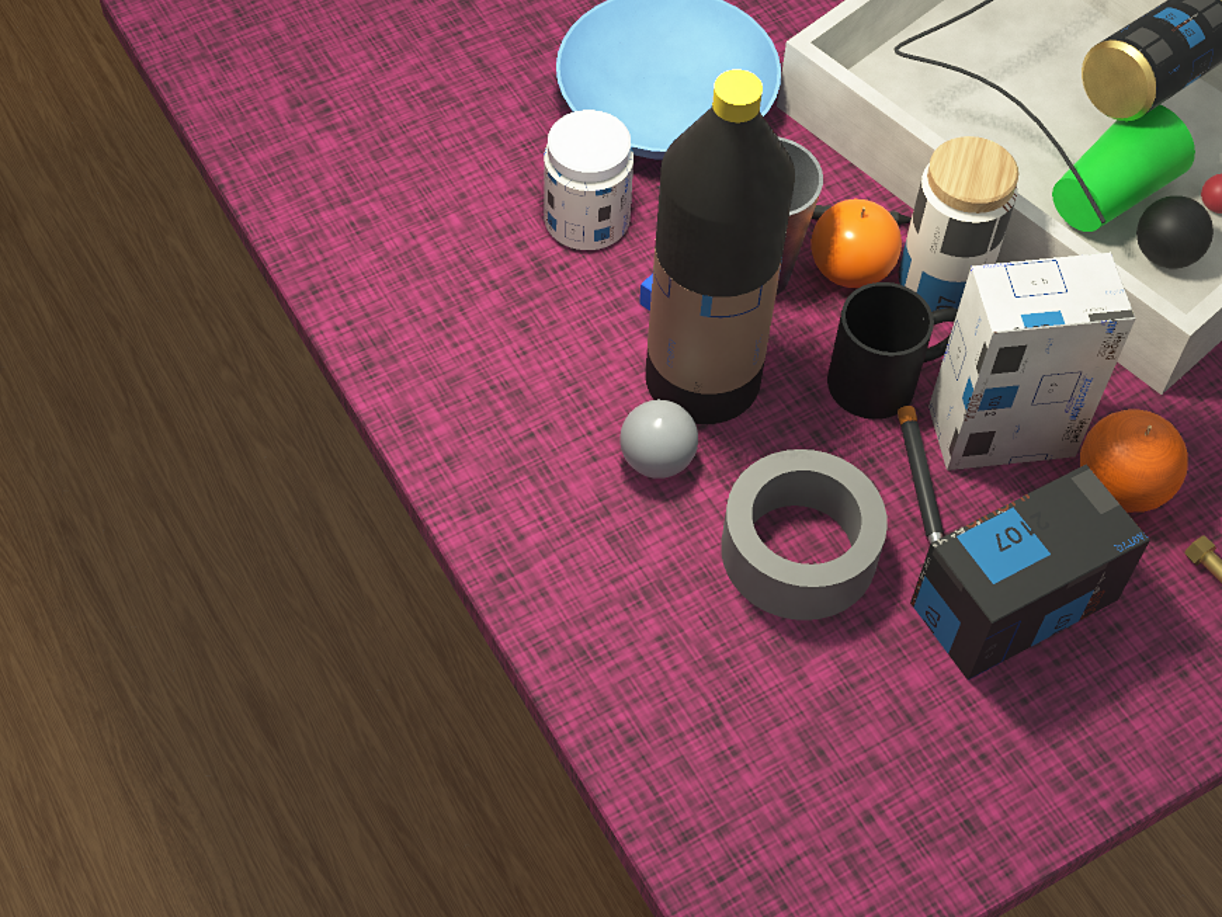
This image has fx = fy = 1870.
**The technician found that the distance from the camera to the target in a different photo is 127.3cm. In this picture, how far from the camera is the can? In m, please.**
1.43

